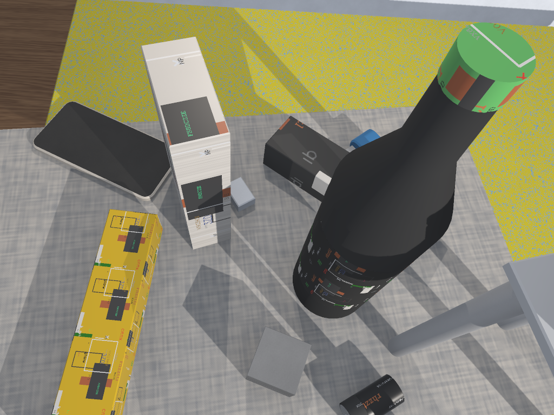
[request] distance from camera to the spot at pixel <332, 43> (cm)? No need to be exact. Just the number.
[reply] 57
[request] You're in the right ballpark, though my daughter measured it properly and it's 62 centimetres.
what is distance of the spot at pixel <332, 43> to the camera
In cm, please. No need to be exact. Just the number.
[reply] 62
